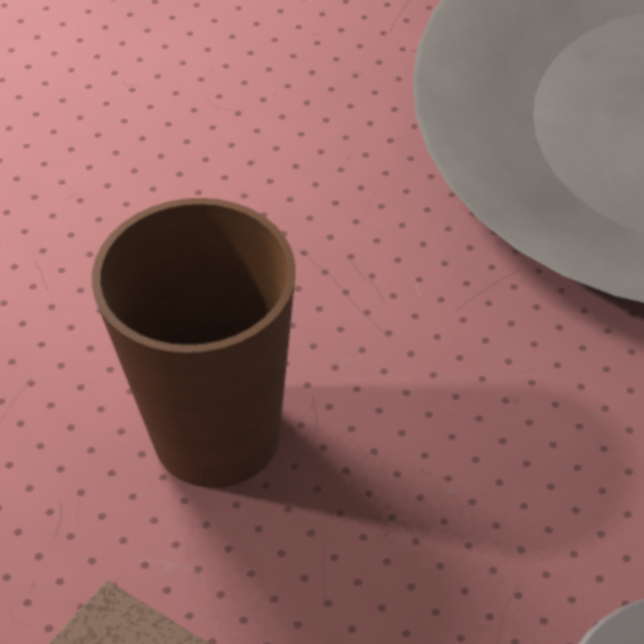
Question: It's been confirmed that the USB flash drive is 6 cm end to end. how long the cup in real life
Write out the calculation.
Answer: Distance ≈ 65.5 cm
Opposite edges: (164, 202), (268, 462)
Apparent size = √((268 − 164)² + (462 − 202)²) = 280 px
Focal length ≈ 1740 px
Actual size = distance × apparent size ÷ focal length = 65.5 × 280 ÷ 1740 = 10.5 cm
